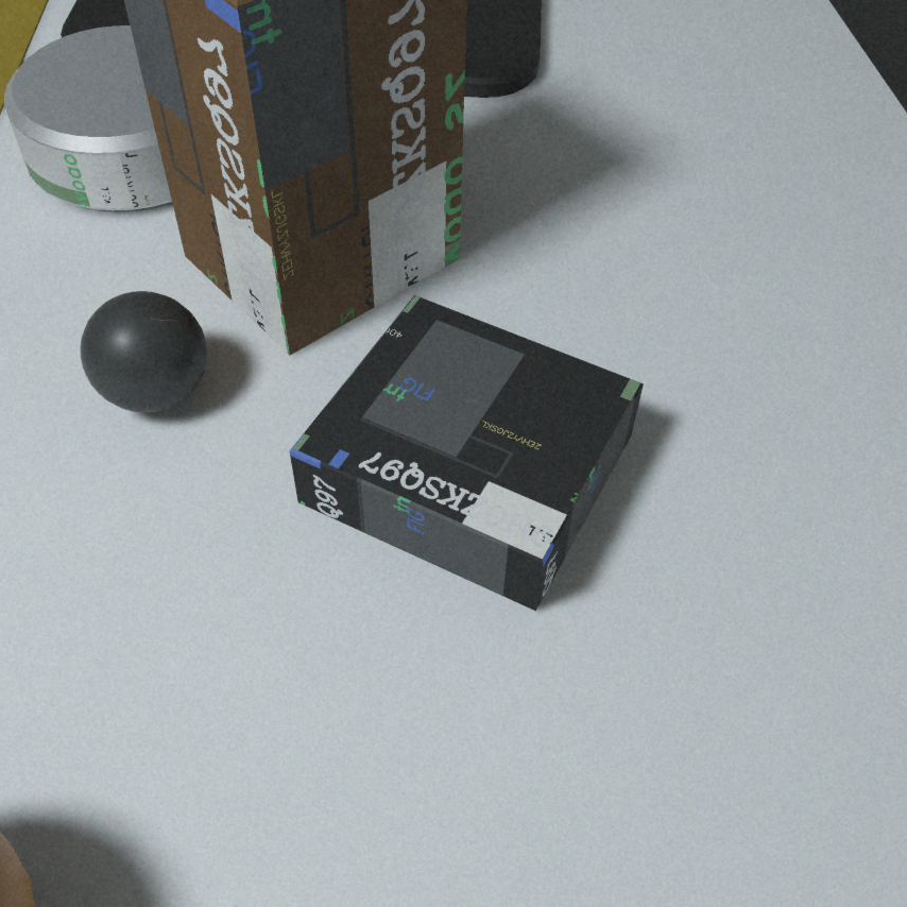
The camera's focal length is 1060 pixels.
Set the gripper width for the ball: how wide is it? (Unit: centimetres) 3.8
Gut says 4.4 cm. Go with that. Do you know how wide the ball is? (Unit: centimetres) 3.8
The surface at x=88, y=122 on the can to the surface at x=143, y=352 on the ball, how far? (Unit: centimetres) 12.4
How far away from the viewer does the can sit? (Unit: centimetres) 40
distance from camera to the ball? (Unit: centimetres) 33.1
